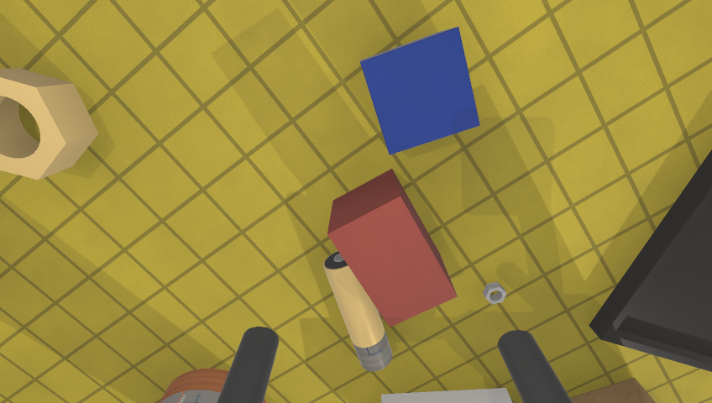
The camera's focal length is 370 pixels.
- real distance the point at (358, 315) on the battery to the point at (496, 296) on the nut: 2.9 inches
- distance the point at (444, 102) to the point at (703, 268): 6.7 inches
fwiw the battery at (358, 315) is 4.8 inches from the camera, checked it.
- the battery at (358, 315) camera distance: 4.8 inches
